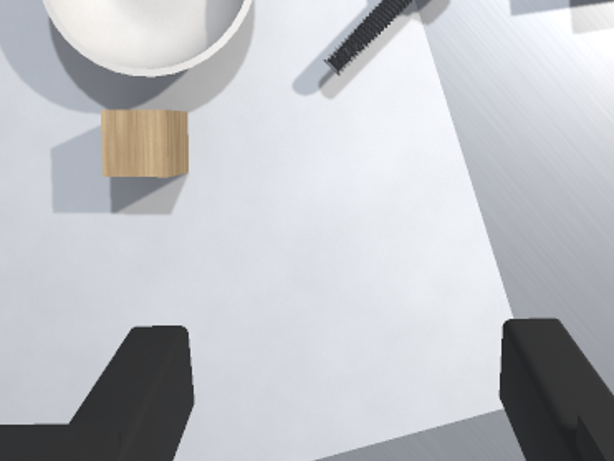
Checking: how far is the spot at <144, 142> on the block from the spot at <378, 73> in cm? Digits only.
10.2
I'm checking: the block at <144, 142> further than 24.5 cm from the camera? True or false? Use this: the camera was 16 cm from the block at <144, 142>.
False.
